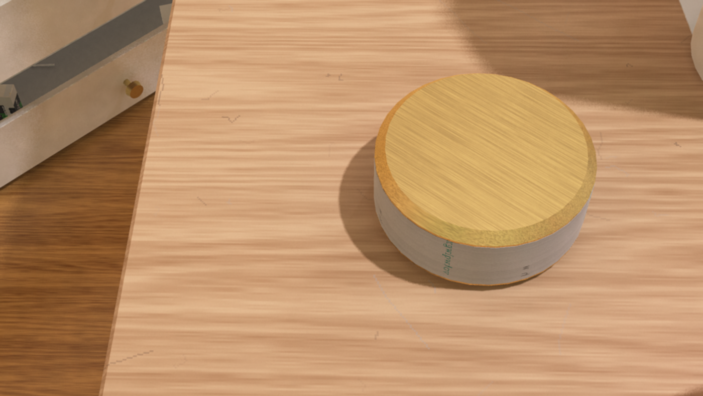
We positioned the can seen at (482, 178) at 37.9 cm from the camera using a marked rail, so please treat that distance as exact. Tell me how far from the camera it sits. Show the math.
Depth ≈ 37.9 cm, as given
There's nothing to calculate: the depth is 37.9 cm.
